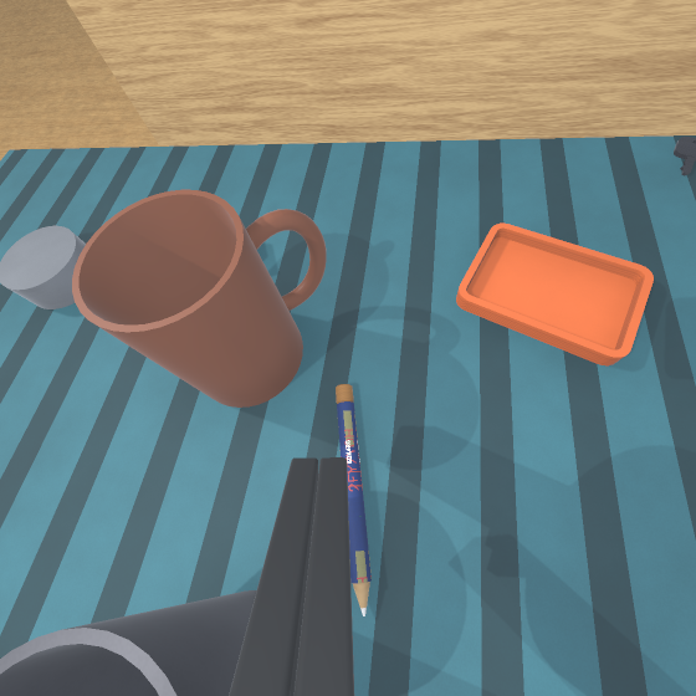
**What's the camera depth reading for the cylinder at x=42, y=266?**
261 mm

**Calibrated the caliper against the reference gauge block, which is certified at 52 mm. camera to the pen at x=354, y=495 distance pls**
183 mm

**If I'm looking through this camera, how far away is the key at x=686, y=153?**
261 mm

